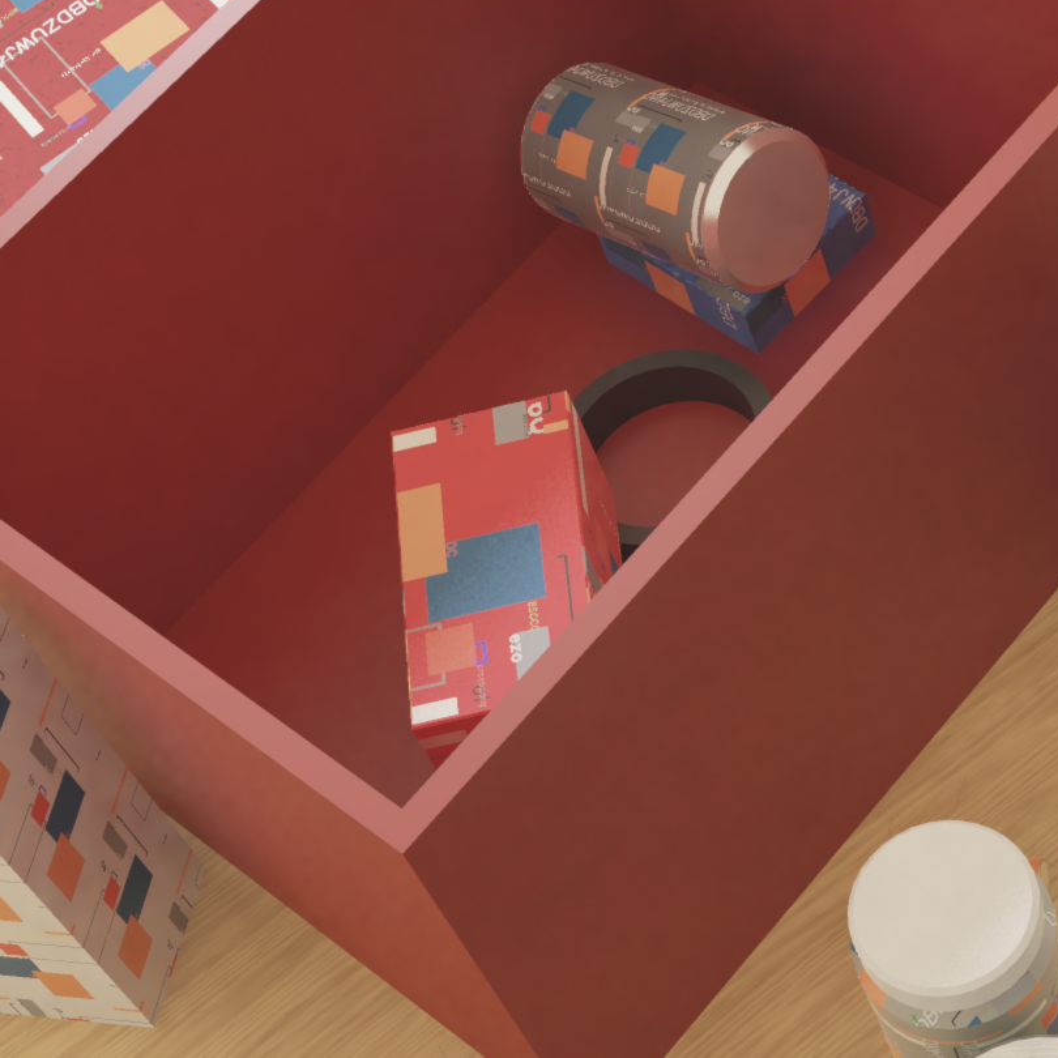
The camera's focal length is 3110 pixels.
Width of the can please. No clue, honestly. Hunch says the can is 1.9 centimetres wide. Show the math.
Distance from the camera ≈ 121.6 cm
Endpoints: (647, 253), (702, 97)
Size in the image = √((702 − 647)² + (253 − 97)²) = 165 px
True size = distance from the camera × size in the image ÷ focal length = 121.6 × 165 ÷ 3110 = 6.5 cm
